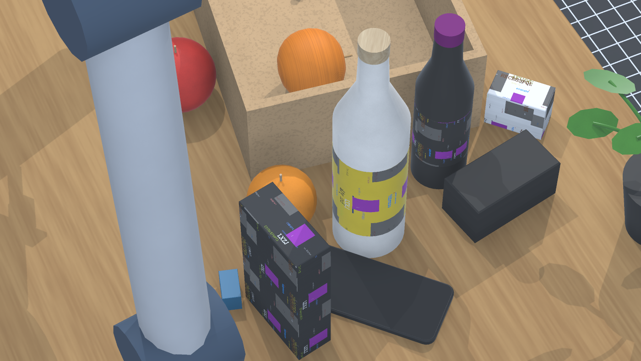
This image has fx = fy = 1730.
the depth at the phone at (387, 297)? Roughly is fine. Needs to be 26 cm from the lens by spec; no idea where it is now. 176 cm.
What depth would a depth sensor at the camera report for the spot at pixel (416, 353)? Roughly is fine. 173 cm.
